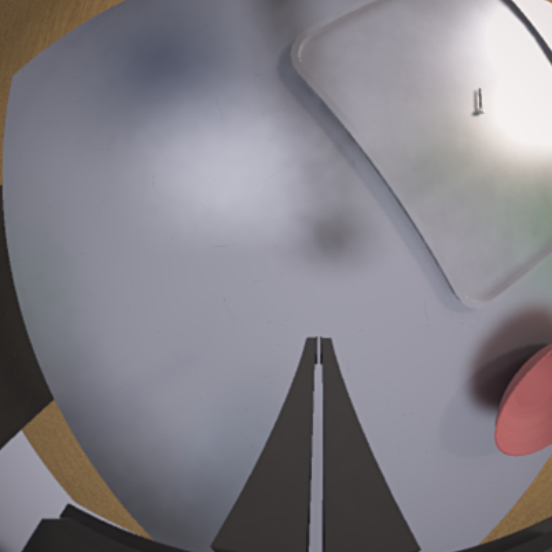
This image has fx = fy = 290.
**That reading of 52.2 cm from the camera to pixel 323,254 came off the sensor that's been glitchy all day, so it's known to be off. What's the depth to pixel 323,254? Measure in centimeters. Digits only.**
25.4

